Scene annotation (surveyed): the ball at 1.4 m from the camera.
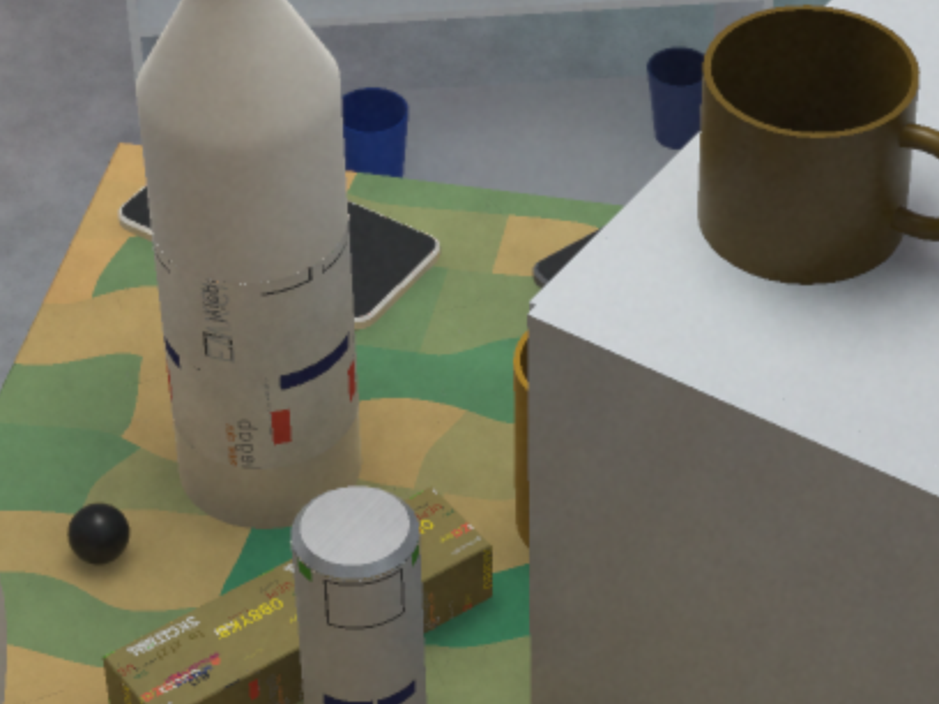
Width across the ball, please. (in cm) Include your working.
Depth = 140.0 cm (your figure)
Opposite edges: (67, 534), (127, 534)
Size in the image = 127 − 67 = 60 px
Focal length ≈ 3070 px
Actual size = depth × size in the image / focal length = 140.0 × 60 / 3070 = 2.7 cm
